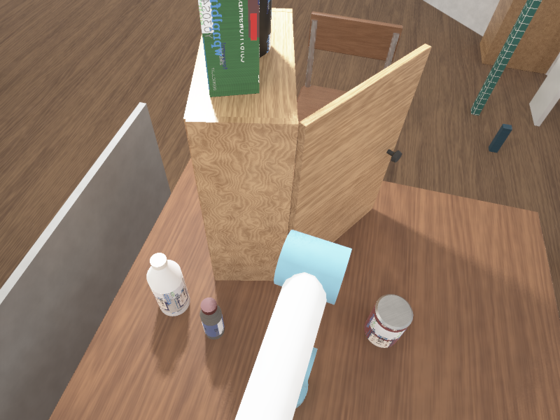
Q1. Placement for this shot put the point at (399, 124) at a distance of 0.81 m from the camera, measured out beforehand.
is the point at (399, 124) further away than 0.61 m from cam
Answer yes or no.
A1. yes

